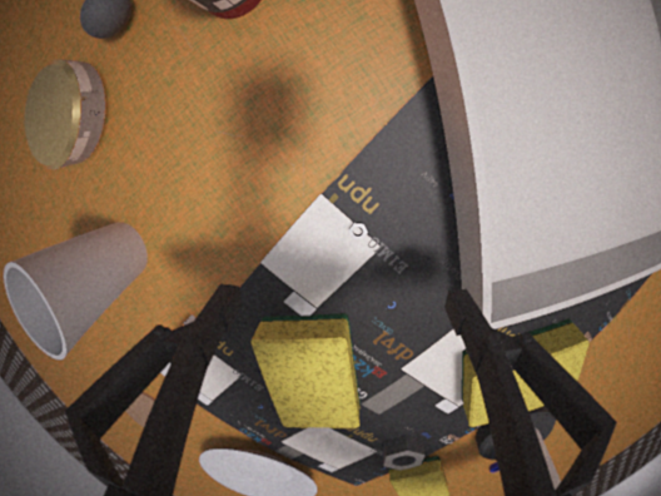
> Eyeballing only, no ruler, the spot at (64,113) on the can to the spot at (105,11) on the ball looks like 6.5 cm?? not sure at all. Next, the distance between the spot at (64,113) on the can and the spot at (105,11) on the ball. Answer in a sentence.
The direct distance between the spot at (64,113) on the can and the spot at (105,11) on the ball works out to 7.5 cm.
